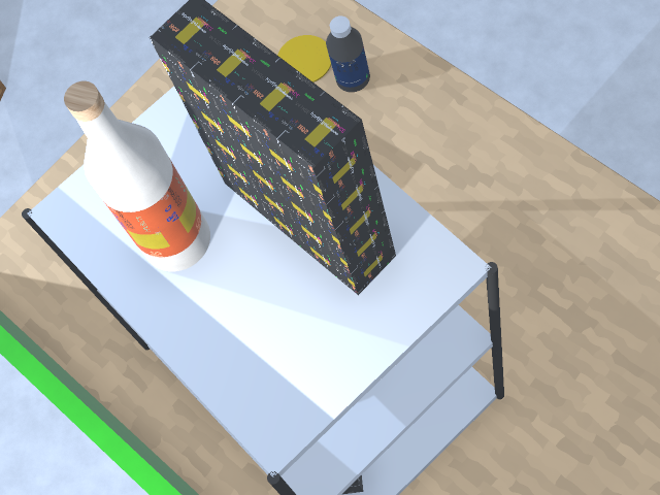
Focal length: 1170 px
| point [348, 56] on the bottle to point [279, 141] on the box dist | 81.8 cm |
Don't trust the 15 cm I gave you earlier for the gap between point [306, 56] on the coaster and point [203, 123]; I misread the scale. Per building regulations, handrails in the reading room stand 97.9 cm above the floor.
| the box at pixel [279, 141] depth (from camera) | 96.2 cm |
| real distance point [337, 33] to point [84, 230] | 59.3 cm |
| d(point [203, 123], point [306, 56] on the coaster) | 78.2 cm |
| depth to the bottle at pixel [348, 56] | 175.3 cm |
